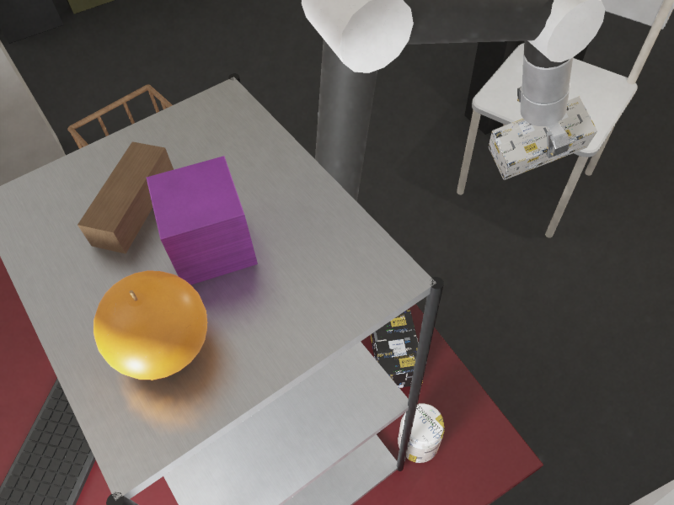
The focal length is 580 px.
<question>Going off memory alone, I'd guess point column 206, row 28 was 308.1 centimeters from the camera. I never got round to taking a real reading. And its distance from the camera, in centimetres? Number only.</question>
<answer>303.7</answer>
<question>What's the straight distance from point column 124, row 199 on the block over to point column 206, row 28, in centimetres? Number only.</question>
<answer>281.5</answer>
